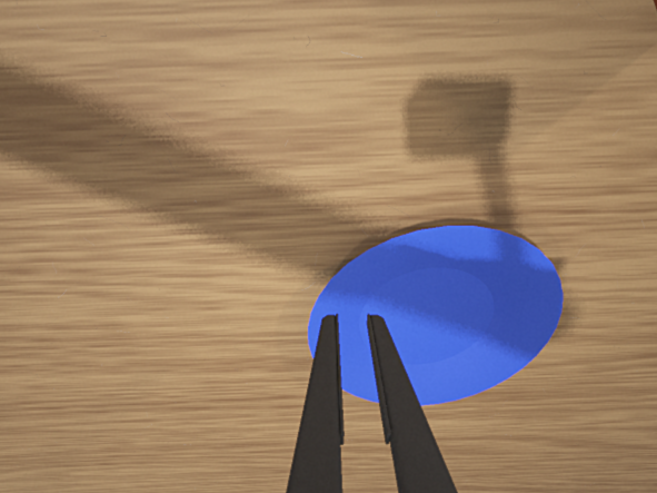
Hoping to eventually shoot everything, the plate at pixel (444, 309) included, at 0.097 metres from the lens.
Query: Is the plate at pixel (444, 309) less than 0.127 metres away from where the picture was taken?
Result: nope
